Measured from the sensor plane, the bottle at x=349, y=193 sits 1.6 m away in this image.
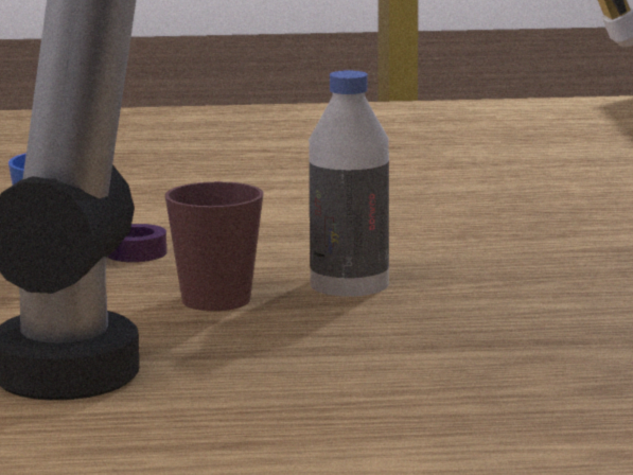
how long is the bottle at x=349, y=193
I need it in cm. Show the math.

Depth = 160.0 cm (your figure)
Endpoints: (348, 71), (348, 295)
Size in the image = 295 - 71 = 224 px
Focal length ≈ 1990 px
True size = depth × size in the image / focal length = 160.0 × 224 / 1990 = 18.0 cm
